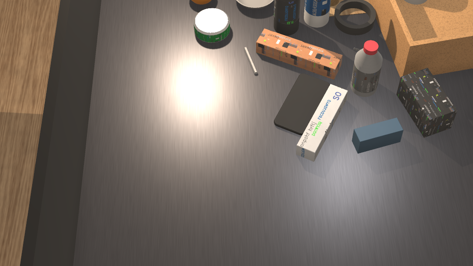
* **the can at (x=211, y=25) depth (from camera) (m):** 1.74
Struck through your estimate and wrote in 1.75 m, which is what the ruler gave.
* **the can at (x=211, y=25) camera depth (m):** 1.75
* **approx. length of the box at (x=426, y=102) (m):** 0.14
